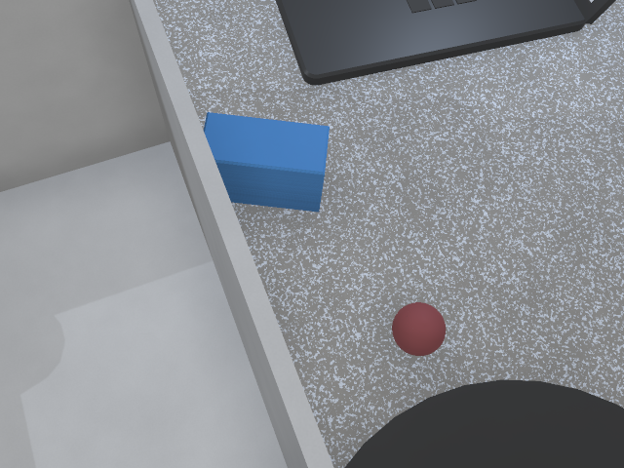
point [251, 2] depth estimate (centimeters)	48
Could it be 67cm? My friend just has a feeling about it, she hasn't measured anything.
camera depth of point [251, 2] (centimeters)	48
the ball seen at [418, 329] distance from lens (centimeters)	35
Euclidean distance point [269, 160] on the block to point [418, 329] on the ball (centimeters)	13
